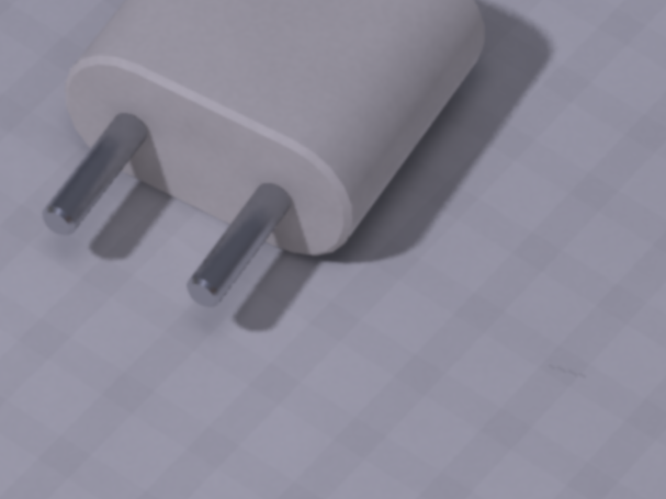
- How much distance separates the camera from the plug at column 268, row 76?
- 0.684 meters.
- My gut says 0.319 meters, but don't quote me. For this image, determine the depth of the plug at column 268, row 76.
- 0.684 meters.
